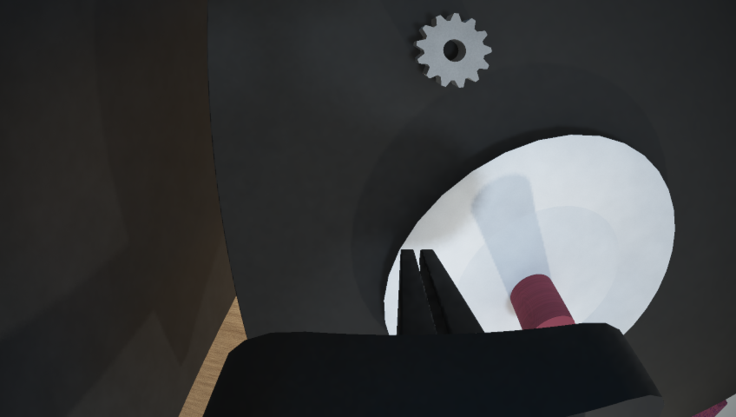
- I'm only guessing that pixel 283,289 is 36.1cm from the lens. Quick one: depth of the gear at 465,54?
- About 16.1cm
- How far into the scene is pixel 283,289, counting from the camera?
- About 26.4cm
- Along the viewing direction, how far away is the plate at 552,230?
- About 22.4cm
